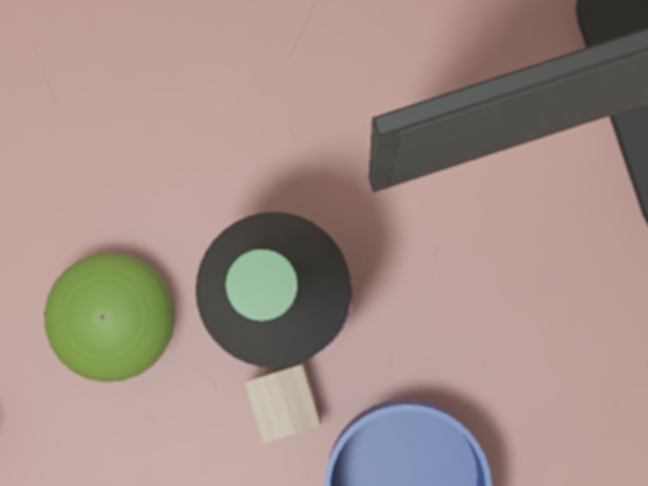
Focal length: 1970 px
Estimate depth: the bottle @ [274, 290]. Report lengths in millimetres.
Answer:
844
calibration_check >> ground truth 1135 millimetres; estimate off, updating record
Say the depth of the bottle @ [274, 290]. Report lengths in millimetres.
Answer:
1135
